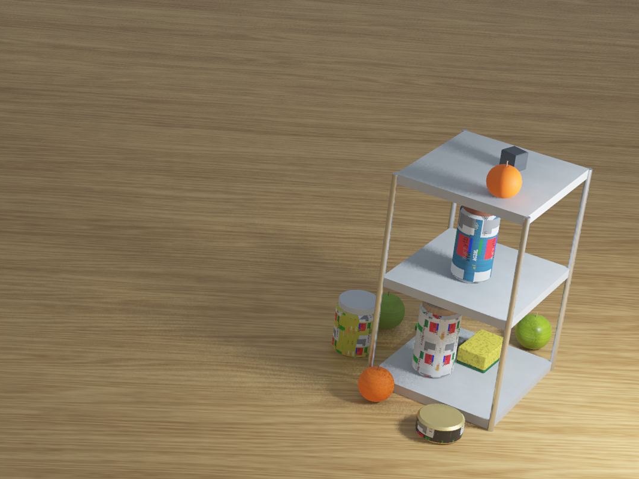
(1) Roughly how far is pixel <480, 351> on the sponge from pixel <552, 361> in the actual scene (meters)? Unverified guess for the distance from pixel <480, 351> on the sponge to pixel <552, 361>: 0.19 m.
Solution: 0.16 m.
